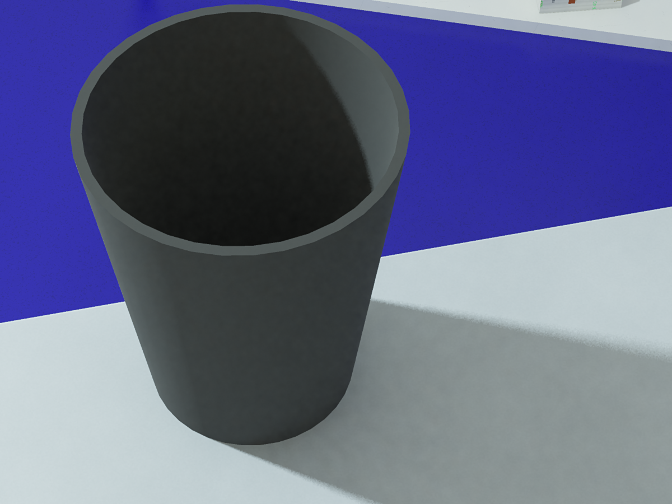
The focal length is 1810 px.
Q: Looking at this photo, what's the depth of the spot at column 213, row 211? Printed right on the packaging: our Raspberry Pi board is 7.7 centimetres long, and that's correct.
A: 55.2 centimetres.
